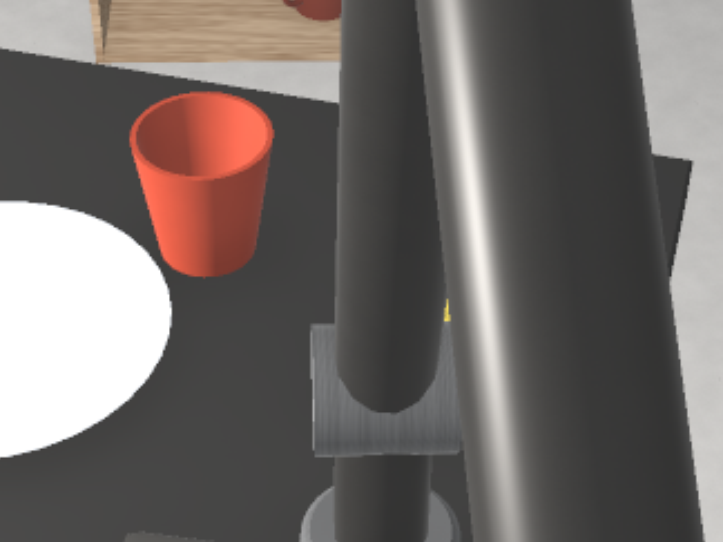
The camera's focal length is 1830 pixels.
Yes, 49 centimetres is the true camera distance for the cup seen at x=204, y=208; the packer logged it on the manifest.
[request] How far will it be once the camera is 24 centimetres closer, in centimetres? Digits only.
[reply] 25
